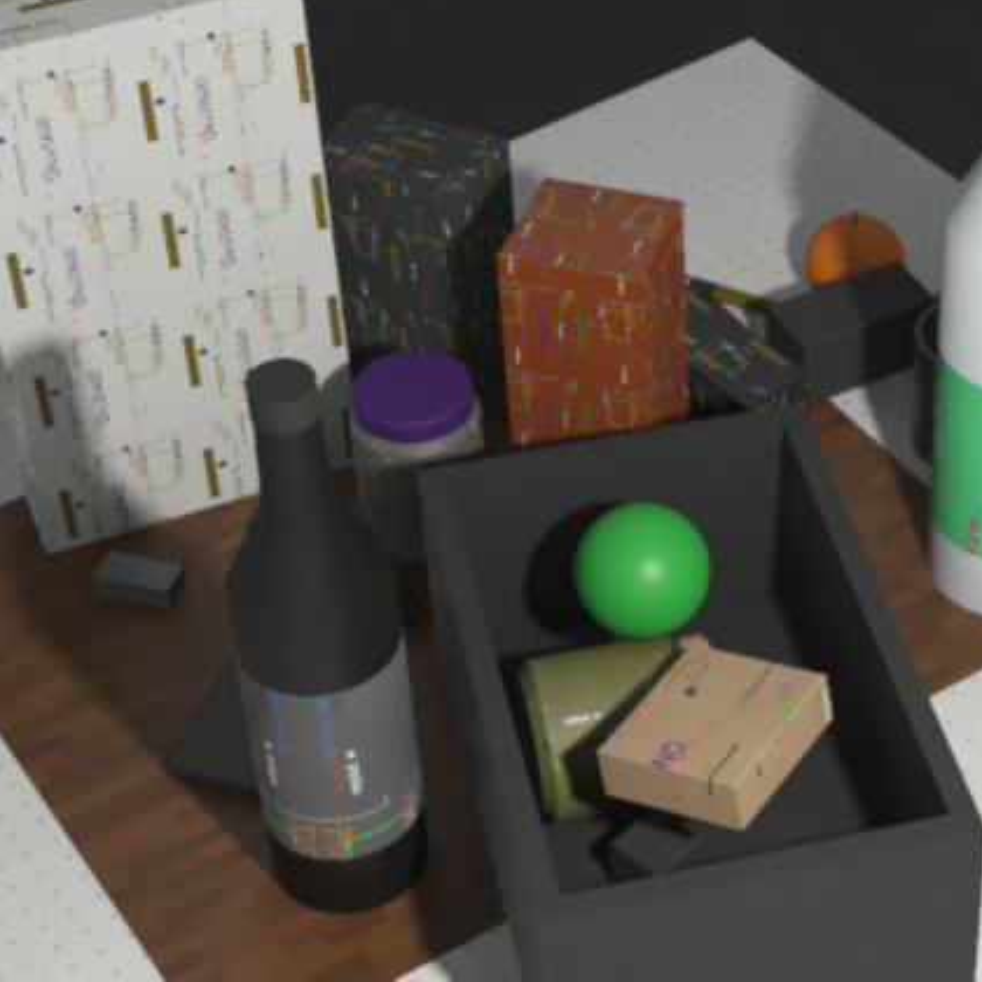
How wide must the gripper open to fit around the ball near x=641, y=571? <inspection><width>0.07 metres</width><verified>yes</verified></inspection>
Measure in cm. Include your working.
Physical size = 7.0 cm (from the question)
There's nothing to calculate: the width is 7.0 cm.
